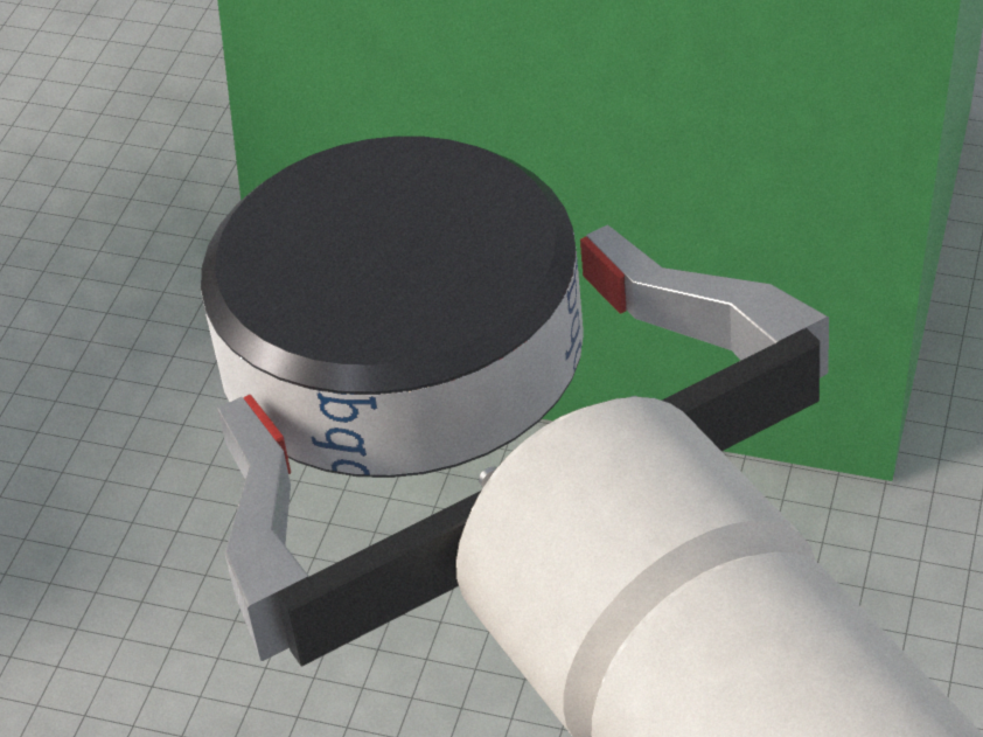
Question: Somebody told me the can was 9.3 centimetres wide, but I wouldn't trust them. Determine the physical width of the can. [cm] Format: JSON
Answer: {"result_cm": 8.2}

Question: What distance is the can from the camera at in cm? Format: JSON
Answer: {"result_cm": 51.5}

